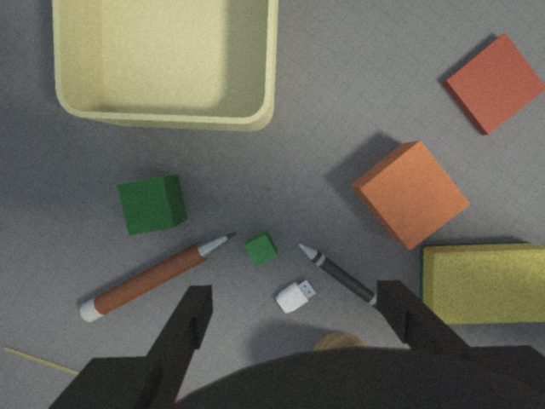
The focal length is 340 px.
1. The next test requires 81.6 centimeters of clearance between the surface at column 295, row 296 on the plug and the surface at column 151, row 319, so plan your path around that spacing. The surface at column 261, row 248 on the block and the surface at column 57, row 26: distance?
20.2 centimeters.
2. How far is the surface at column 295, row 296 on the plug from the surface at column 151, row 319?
12.9 centimeters.
